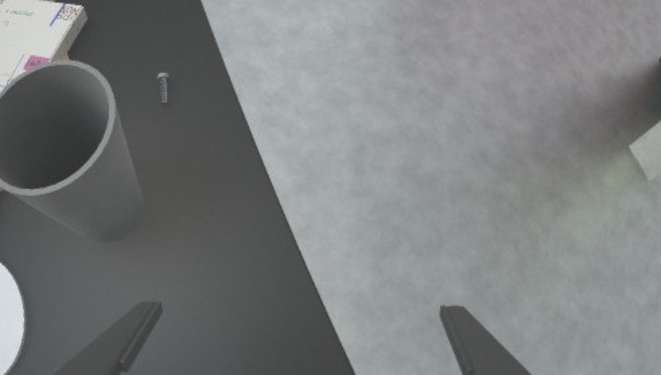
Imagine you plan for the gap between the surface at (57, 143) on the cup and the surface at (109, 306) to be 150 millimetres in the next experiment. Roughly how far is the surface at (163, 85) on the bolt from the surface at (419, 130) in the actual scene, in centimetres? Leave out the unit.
93.4

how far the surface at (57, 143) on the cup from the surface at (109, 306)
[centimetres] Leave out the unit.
10.8

